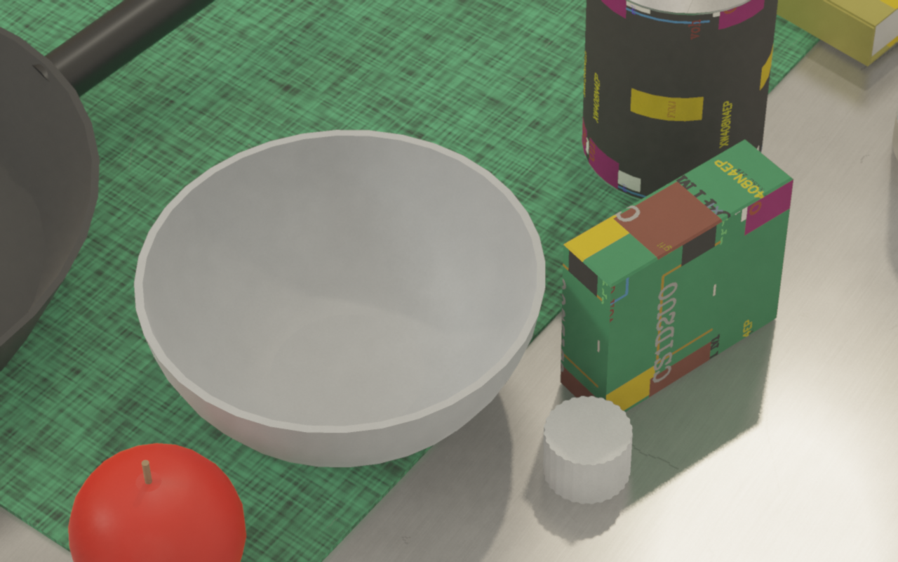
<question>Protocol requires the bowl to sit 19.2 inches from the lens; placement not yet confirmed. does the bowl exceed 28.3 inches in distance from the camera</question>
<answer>Yep</answer>
